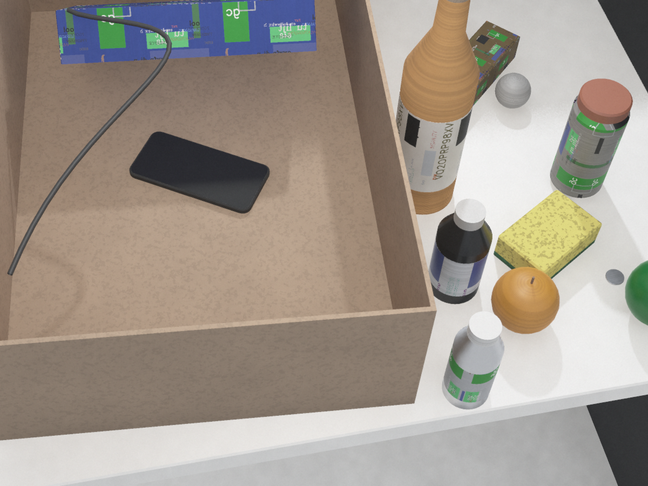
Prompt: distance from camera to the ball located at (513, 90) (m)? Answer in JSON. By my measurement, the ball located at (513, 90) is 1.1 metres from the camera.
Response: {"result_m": 1.1}

